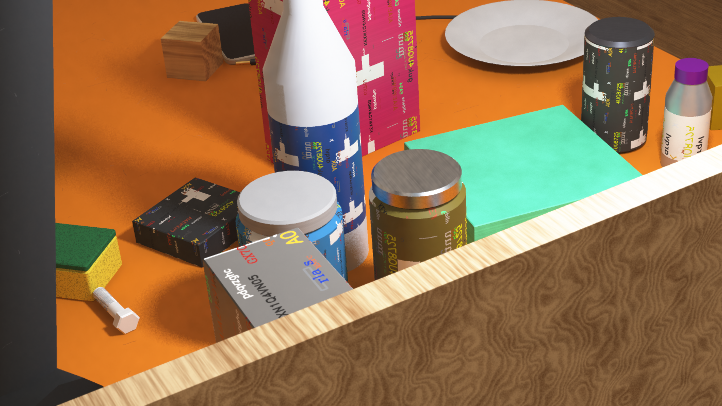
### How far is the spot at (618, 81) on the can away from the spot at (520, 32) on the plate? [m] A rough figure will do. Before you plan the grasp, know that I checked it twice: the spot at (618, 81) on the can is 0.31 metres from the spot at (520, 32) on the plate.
It comes to 0.31 metres.

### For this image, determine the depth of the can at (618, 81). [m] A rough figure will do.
1.15 metres.

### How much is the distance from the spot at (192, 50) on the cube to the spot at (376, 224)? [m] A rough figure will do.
0.53 metres

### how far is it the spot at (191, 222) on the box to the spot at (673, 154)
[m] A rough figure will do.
0.46 metres

